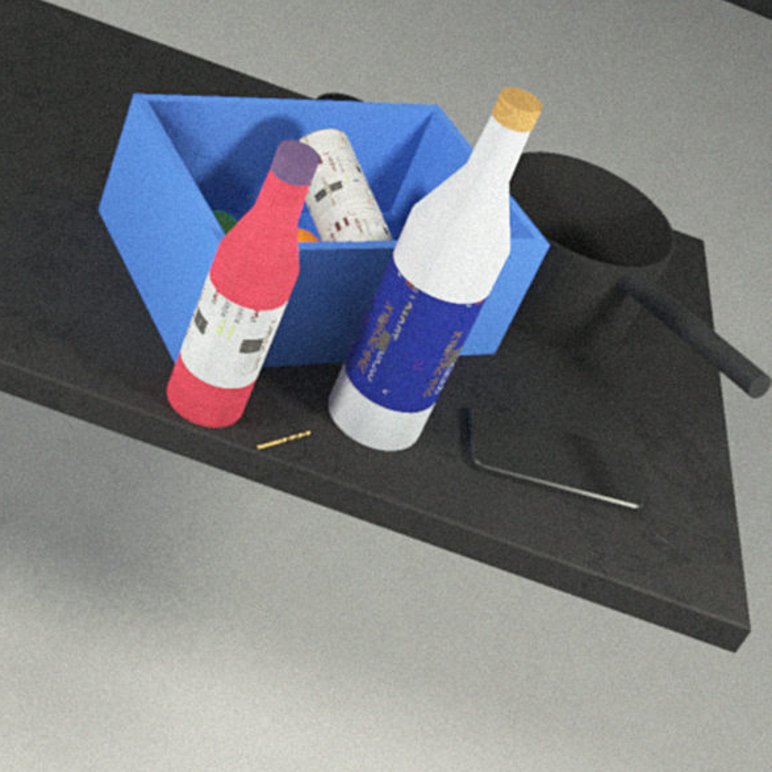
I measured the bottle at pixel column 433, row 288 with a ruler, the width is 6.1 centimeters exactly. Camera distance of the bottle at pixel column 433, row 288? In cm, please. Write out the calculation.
Physical span ≈ 6.1 cm (as stated)
Edge pixels: (395, 246), (490, 288)
Span in pixels = √((490 − 395)² + (288 − 246)²) = 104 px
Focal length ≈ 1590 px
Depth = focal length × physical span / span in pixels = 1590 × 6.1 / 104 = 93.3 cm
